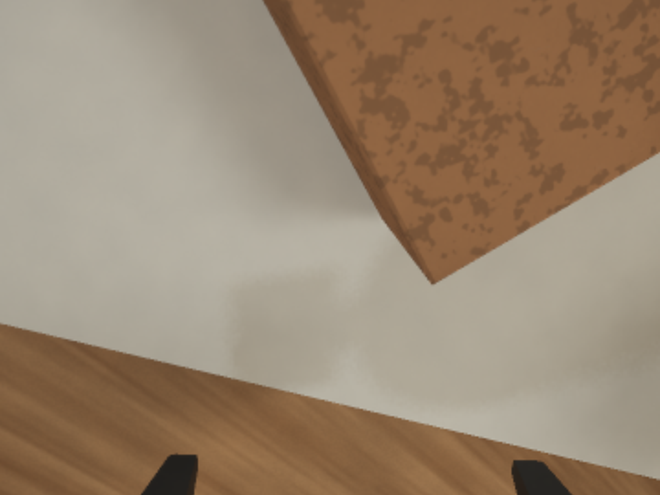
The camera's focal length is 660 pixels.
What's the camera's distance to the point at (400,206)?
around 0.127 meters

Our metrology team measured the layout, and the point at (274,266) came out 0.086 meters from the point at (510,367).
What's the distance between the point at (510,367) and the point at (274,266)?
0.086 meters

